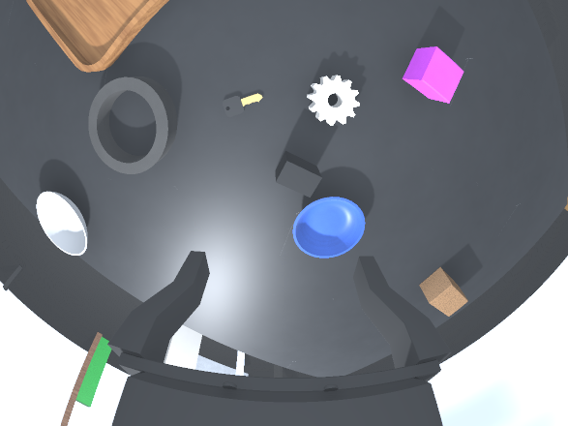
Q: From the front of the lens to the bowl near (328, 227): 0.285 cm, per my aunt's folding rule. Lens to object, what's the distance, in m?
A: That 0.285 cm doesn't fit this picture. I'd estimate 0.285 meters.
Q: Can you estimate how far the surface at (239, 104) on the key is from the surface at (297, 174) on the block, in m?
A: Roughly 0.087 meters
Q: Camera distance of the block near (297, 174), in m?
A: Roughly 0.219 meters
